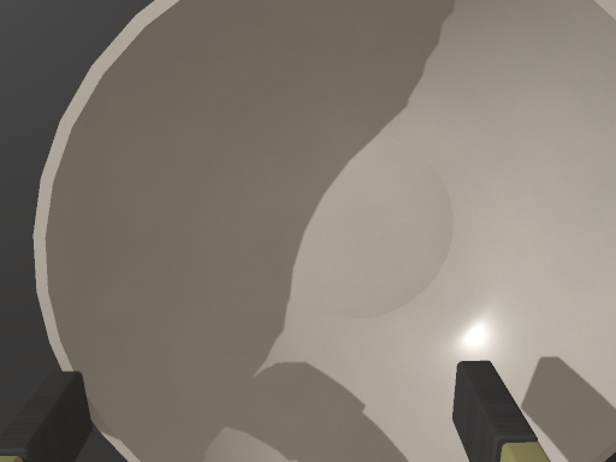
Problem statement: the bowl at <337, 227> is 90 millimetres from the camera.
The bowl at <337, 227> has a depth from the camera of 90 millimetres.
